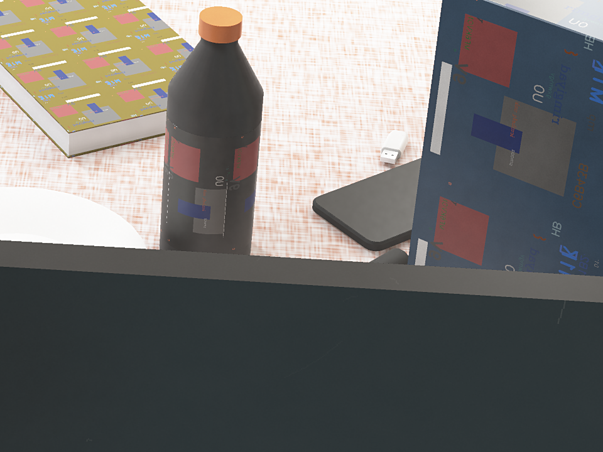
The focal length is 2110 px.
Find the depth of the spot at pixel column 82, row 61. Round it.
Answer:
roughly 6 feet
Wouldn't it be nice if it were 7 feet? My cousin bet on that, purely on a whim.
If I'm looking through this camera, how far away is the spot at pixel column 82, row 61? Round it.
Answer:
roughly 6 feet
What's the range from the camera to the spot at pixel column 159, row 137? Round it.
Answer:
roughly 6 feet
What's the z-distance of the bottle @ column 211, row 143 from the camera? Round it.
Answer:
roughly 5 feet
